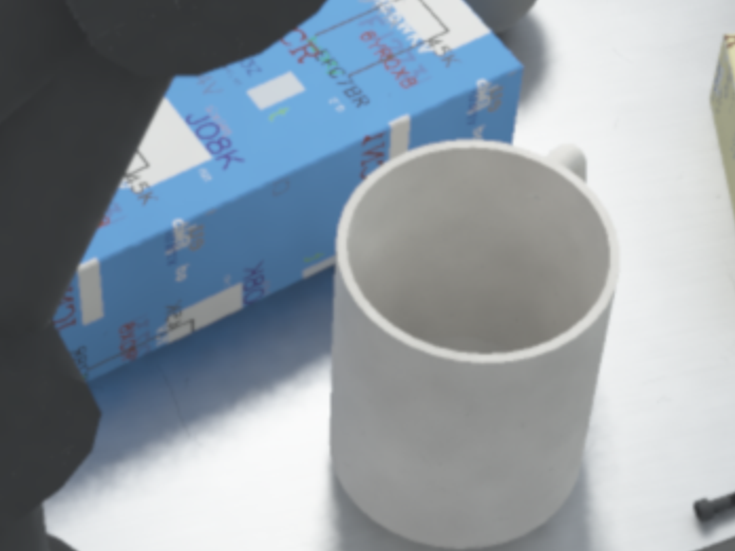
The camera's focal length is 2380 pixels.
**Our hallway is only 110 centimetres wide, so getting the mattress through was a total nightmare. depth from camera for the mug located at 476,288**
83.3 centimetres

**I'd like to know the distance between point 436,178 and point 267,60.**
10.2 centimetres

